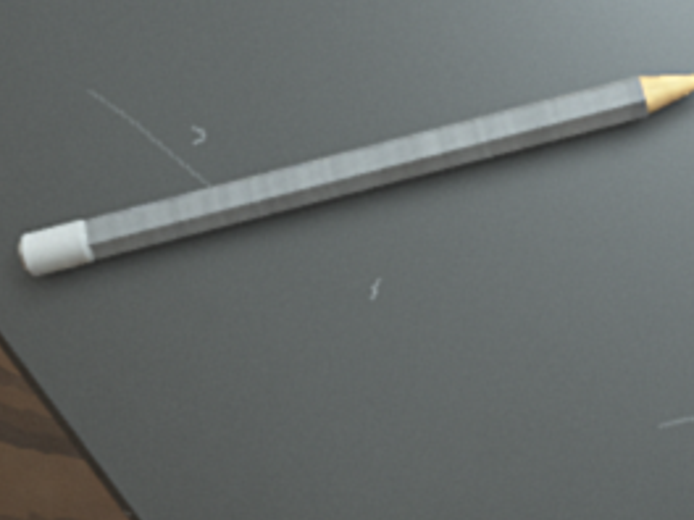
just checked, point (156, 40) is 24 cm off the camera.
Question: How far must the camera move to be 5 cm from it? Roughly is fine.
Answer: 19 cm

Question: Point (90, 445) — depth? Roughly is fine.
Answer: 23 cm

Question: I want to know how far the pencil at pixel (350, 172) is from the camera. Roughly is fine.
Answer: 22 cm

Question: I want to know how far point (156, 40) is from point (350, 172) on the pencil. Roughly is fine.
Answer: 5 cm

